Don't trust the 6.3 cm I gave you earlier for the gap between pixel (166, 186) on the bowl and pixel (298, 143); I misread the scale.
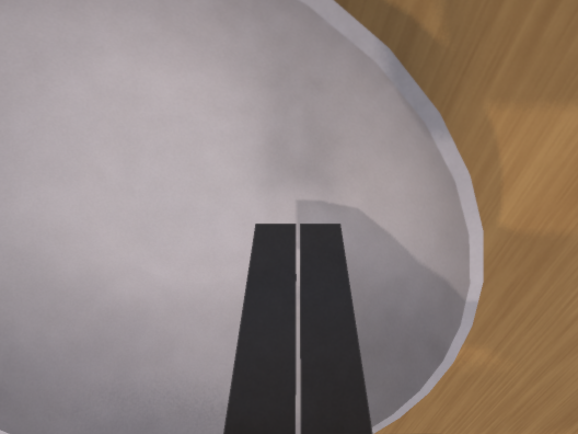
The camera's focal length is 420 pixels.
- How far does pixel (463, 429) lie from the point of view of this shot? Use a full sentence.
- Measured from the camera, pixel (463, 429) is 22.7 cm away.
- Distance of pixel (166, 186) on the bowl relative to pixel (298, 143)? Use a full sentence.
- The distance from pixel (166, 186) on the bowl to pixel (298, 143) is 4.8 cm.
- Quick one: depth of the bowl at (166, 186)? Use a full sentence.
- Relative to the camera, the bowl at (166, 186) sits at a depth of 14.4 cm.
